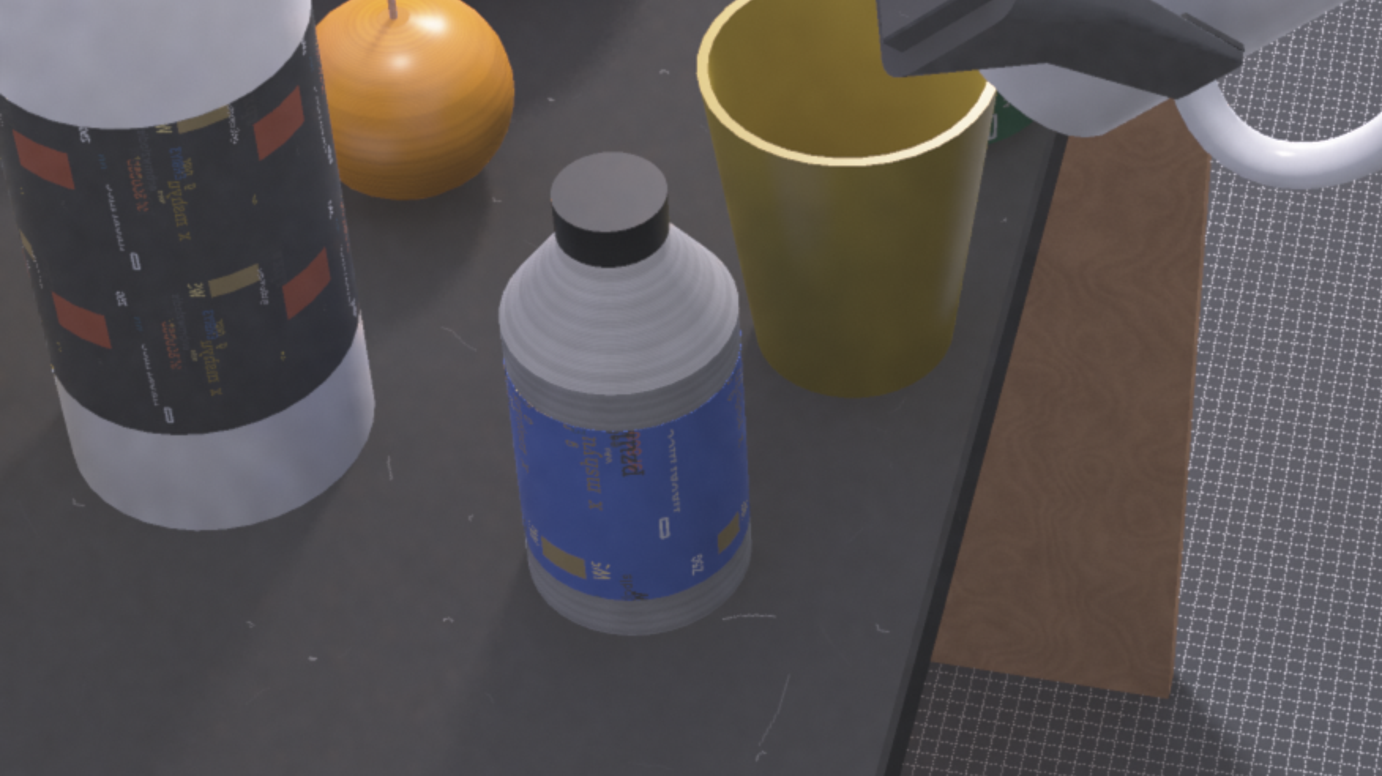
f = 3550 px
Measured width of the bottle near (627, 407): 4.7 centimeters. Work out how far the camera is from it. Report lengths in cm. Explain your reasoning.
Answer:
Actual size ~ 4.7 cm, as given
Endpoints: (510, 406), (742, 380)
Apparent size = sqrt((742 - 510)**2 + (406 - 380)**2) = 233 px
Depth = focal length * actual size / apparent size = 3550 * 4.7 / 233 = 71.6 cm
